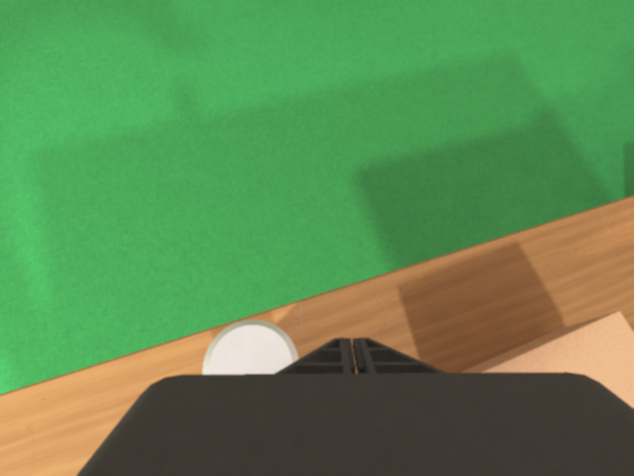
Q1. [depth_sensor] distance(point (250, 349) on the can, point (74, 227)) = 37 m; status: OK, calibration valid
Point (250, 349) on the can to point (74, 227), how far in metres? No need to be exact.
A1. That 37 m doesn't fit this picture. I'd estimate 1.33 m.

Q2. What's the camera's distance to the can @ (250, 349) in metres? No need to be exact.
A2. About 0.24 m

